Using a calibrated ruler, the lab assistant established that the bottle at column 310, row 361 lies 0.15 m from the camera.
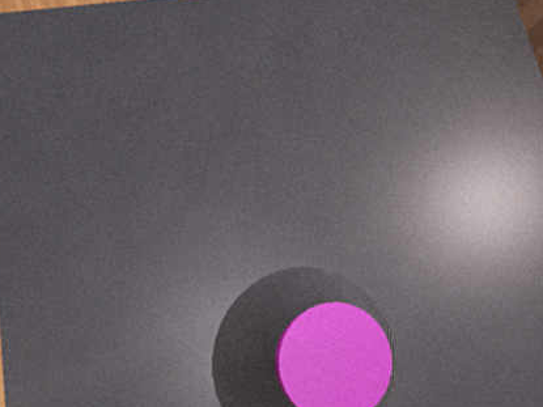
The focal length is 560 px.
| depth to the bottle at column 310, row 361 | 0.15 m. |
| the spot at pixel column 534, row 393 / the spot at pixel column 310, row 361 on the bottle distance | 0.27 m. |
